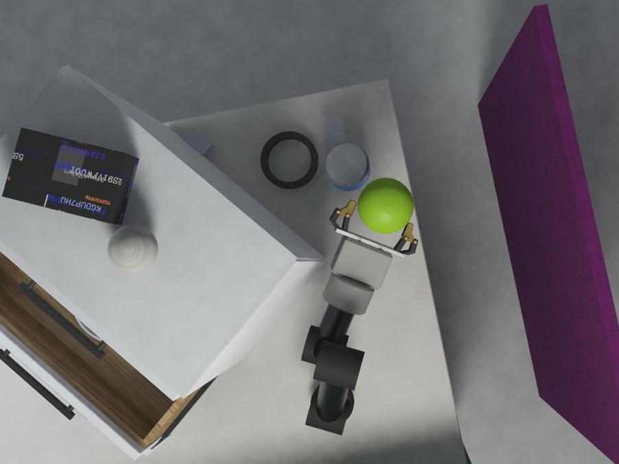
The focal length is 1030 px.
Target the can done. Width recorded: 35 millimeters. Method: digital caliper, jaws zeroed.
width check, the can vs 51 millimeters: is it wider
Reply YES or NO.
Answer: NO
